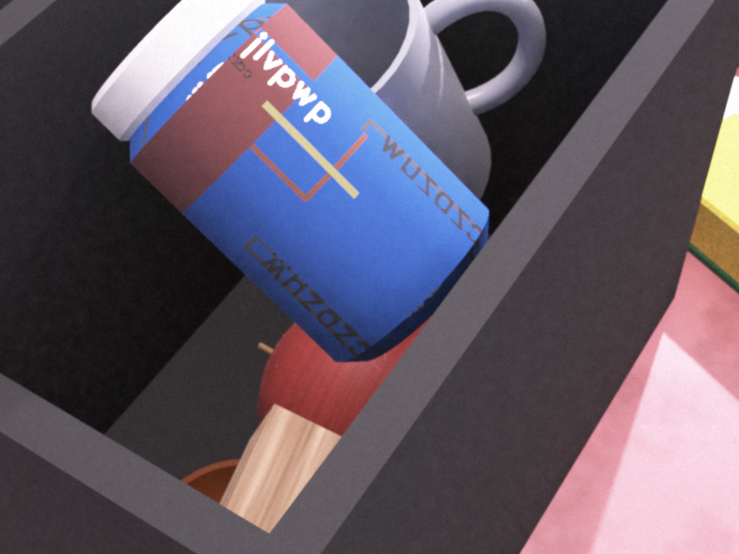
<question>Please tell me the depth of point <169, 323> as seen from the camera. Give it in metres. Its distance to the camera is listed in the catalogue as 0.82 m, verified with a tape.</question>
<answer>0.82</answer>
